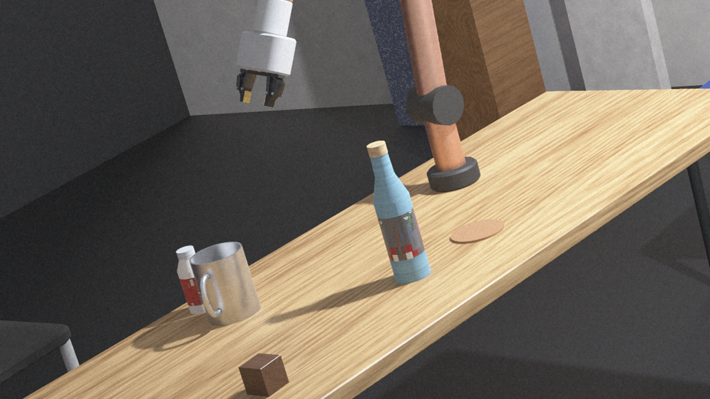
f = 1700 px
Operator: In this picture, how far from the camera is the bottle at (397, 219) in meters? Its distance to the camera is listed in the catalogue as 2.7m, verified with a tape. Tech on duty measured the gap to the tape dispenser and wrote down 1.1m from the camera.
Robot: 2.7m
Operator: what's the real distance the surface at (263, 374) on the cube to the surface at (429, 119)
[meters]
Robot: about 0.8m
